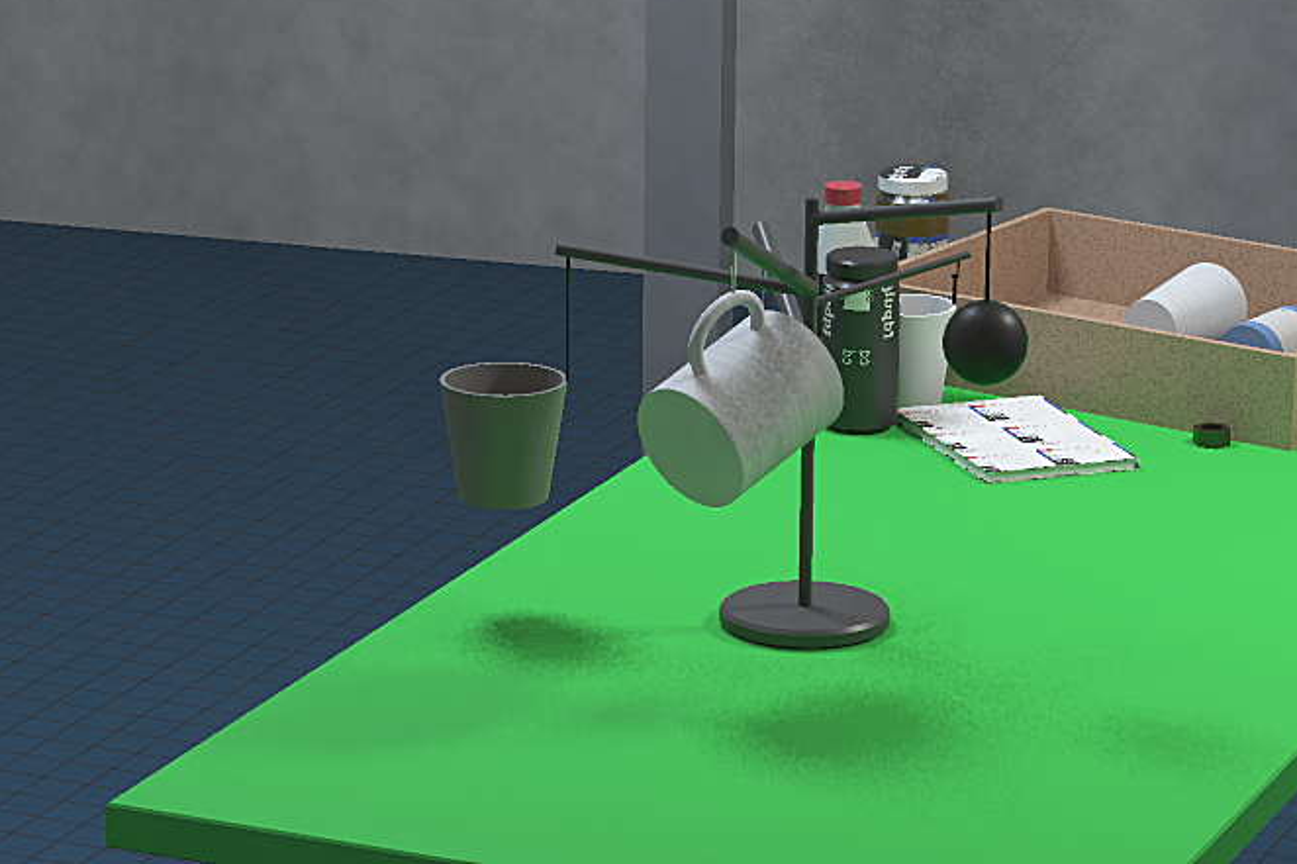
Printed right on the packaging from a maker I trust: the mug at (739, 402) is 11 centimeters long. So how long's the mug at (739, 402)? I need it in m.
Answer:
0.11
